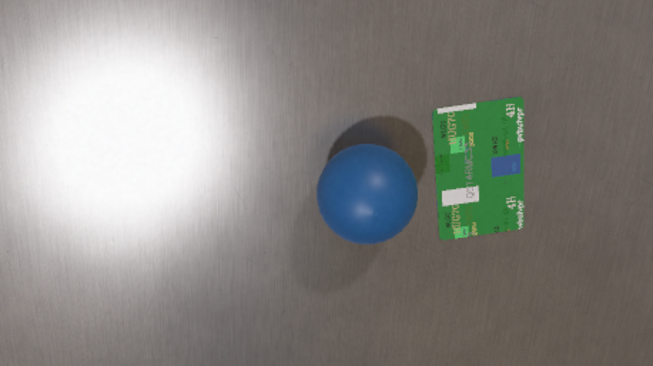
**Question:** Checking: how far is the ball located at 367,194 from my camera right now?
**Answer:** 0.323m.

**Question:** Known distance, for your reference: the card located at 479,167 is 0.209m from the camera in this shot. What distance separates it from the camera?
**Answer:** 0.209m.

